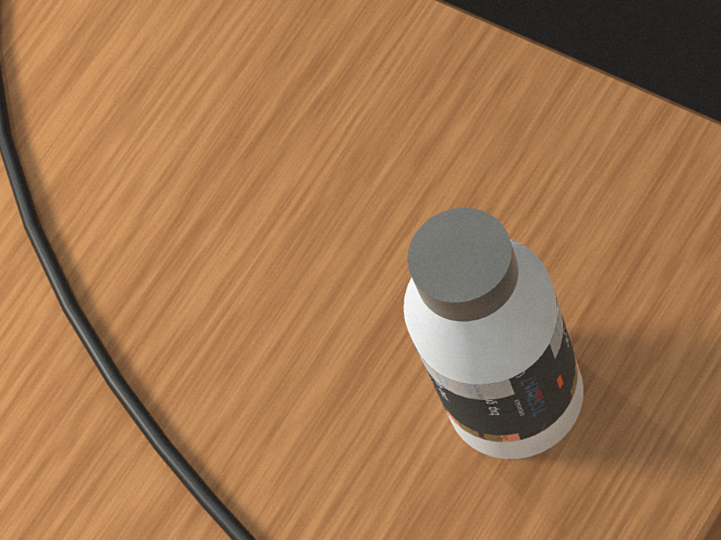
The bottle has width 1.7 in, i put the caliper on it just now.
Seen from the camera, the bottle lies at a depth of 25.7 in.
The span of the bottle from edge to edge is 1.7 in.
